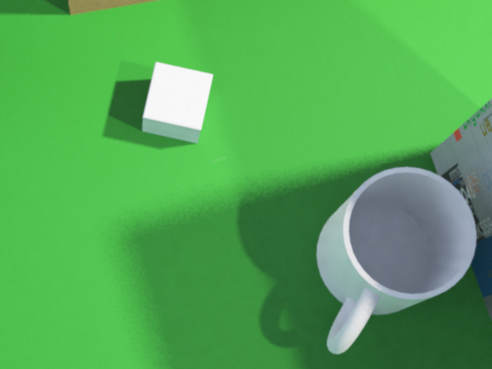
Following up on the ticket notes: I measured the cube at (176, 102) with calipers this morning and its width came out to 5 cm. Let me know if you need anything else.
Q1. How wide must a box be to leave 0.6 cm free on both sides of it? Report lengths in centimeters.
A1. 6.2 cm.

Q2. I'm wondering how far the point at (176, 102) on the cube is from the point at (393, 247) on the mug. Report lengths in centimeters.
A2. About 23 cm.

